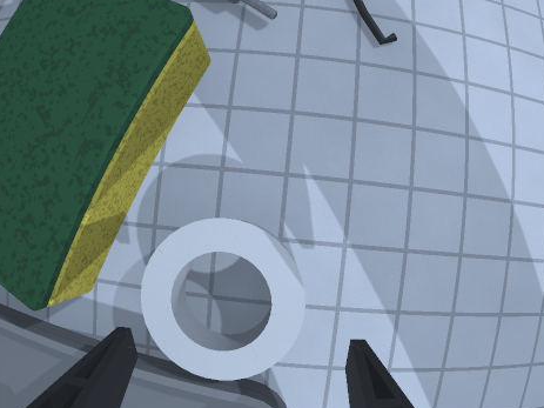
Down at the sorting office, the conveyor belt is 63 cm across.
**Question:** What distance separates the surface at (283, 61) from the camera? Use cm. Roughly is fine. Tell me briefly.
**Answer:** Close to 14 cm.

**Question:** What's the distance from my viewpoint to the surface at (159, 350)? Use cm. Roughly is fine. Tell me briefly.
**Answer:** Approximately 13 cm.

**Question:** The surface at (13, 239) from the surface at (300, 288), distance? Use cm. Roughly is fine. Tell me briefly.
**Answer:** About 9 cm, straight-line.

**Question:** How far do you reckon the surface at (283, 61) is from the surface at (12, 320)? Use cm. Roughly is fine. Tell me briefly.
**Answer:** Around 15 cm, point to point.

